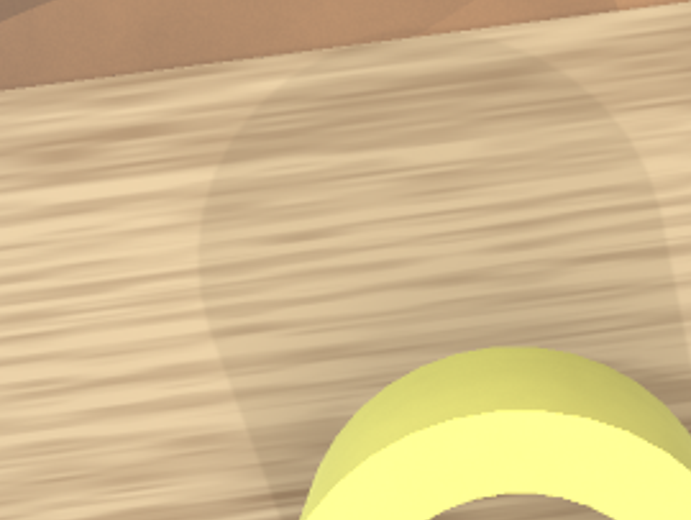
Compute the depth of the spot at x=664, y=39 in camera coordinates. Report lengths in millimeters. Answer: 262
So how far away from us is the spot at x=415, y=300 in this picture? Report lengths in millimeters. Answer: 285
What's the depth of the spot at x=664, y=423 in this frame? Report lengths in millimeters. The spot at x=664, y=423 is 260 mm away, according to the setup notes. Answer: 260
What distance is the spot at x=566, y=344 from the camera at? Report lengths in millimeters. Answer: 282
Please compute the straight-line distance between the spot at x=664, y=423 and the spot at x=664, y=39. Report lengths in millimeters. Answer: 95
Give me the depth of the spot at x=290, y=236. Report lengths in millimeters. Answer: 285
